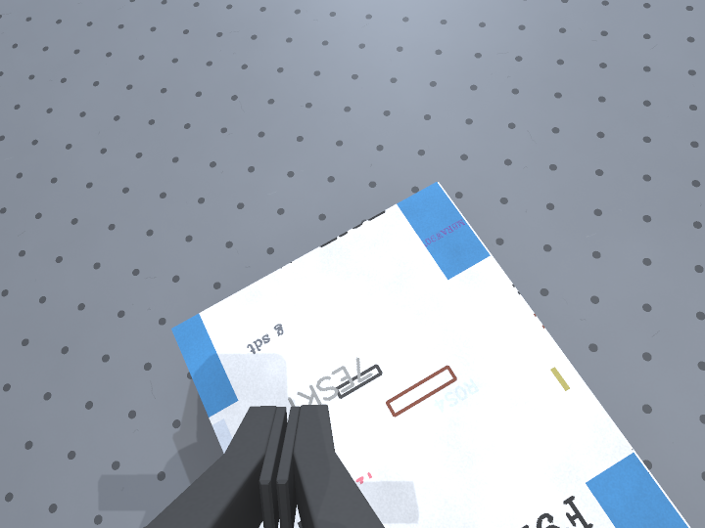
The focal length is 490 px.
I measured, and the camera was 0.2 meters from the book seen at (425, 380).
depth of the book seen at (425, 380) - 0.2 meters
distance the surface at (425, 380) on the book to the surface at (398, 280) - 0.045 meters
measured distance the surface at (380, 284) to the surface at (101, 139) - 0.198 meters
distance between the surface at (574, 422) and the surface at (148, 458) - 0.188 meters
